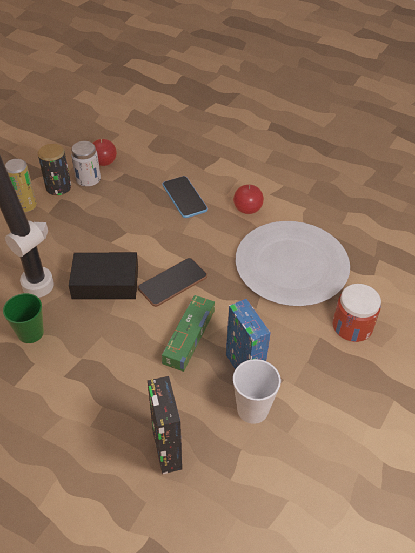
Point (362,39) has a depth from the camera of 2187 millimeters.
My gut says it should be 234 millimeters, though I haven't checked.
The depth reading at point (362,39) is 2187 millimeters.
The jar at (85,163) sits 1614 millimeters from the camera.
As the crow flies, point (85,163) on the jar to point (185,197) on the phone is 264 millimeters.
